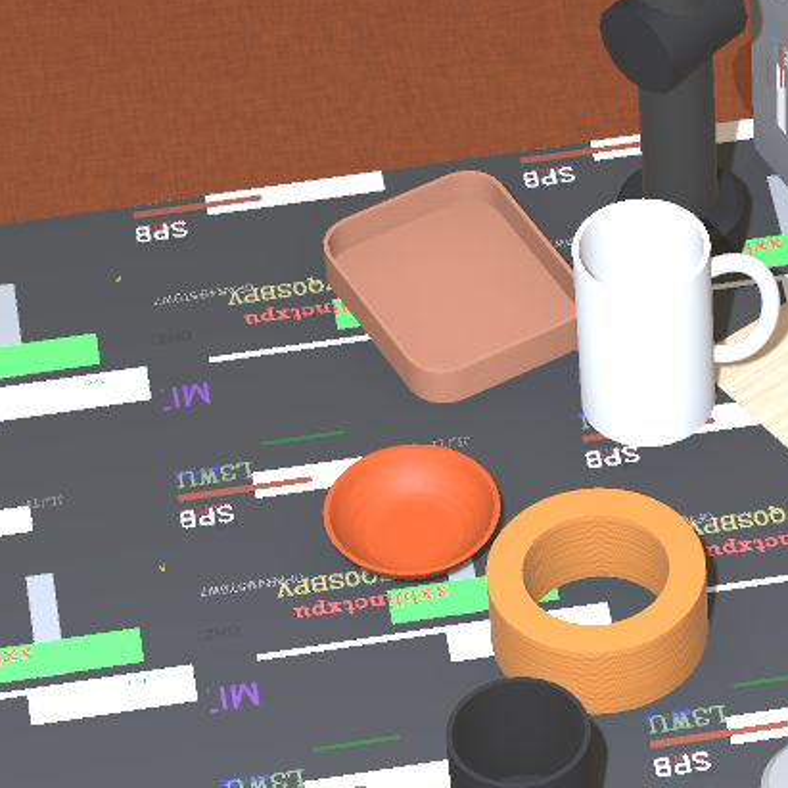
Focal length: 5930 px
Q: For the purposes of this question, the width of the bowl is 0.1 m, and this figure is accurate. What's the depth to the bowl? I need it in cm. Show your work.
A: Real size = 10.0 cm (your figure)
Endpoints: (324, 511), (499, 511)
Size in pixels = 499 - 324 = 175 px
Depth = focal length × real size / size in pixels = 5930 × 10.0 / 175 = 338.9 cm
